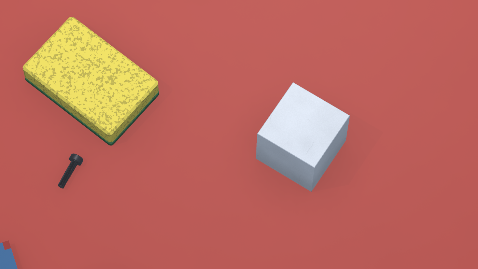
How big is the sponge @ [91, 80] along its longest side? approx. 10 centimeters
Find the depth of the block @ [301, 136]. approx. 151 centimeters
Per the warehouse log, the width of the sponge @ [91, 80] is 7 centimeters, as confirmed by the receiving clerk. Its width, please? 7 centimeters
